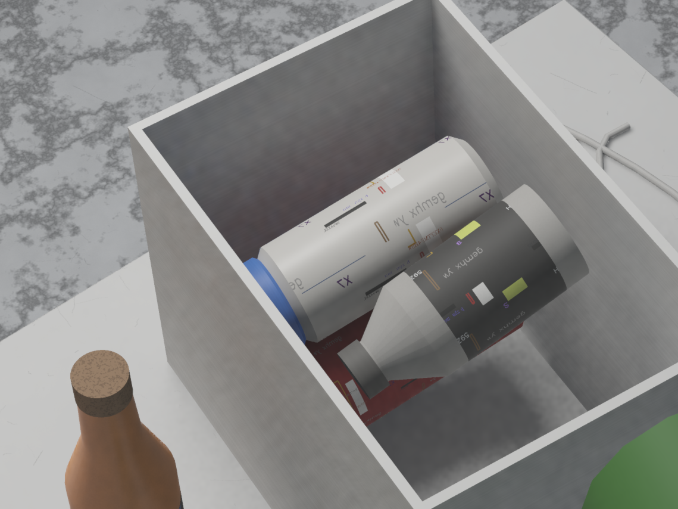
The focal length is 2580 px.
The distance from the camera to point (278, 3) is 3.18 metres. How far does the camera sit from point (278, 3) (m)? 3.18 meters
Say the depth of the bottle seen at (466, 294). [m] 1.58 meters
